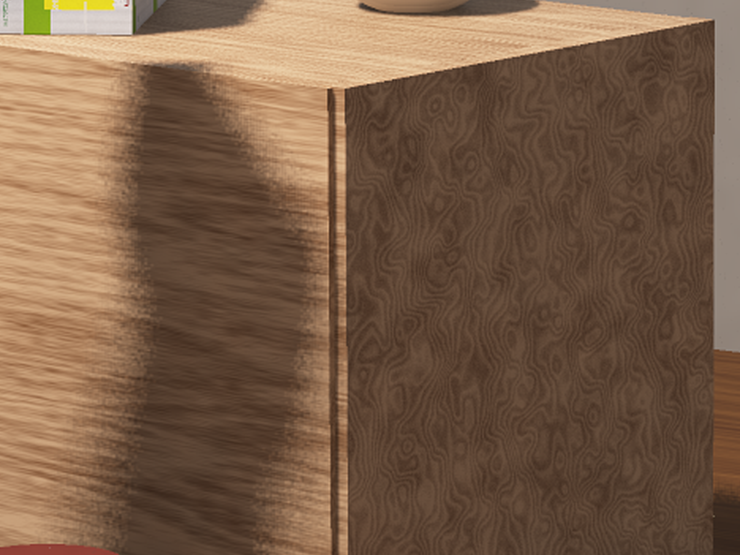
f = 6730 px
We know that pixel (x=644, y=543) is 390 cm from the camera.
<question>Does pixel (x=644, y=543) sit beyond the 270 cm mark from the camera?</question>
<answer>yep</answer>
